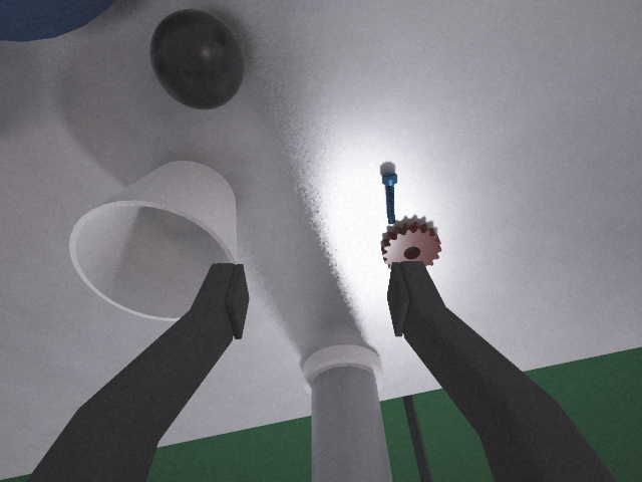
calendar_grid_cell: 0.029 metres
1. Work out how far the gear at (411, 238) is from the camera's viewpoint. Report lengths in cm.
27.6 cm
